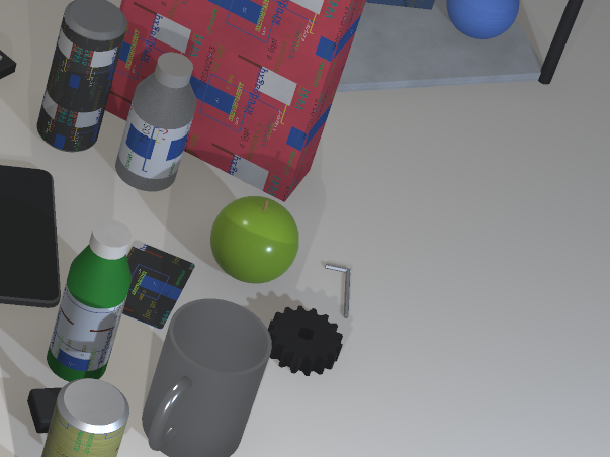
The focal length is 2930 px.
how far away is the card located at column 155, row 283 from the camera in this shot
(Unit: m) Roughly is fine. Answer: Around 2.4 m
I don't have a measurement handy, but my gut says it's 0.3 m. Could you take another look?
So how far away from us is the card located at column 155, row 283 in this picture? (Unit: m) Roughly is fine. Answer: Around 2.4 m
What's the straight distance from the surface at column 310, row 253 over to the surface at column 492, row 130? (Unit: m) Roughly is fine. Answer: Around 0.3 m
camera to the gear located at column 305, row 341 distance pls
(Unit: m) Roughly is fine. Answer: Around 2.4 m
